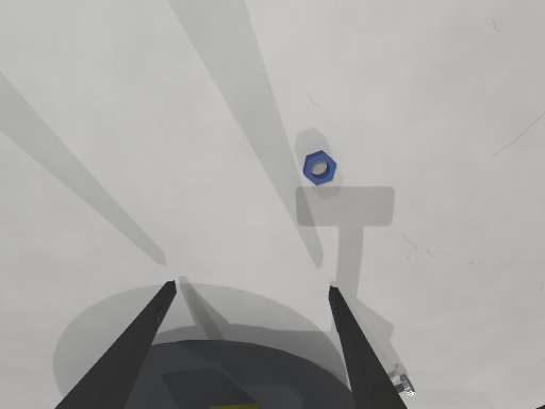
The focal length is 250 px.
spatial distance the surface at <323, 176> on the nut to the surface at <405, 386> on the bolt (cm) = 20
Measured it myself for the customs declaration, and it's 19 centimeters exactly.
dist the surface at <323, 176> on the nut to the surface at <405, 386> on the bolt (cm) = 19
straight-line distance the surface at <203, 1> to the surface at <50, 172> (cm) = 12
